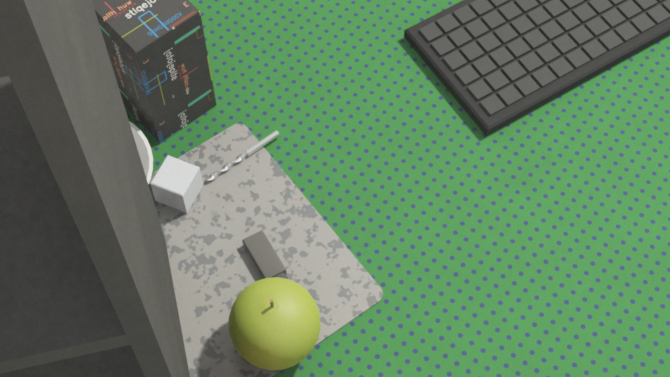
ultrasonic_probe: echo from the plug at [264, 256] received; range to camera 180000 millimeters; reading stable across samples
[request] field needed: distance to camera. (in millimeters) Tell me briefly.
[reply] Roughly 870 millimeters. The 180000 millimeters figure must have the wrong number or unit.
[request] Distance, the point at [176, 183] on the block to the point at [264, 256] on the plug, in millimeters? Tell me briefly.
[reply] It comes to 94 millimeters.
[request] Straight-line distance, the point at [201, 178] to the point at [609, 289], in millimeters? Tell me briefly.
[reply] approx 349 millimeters
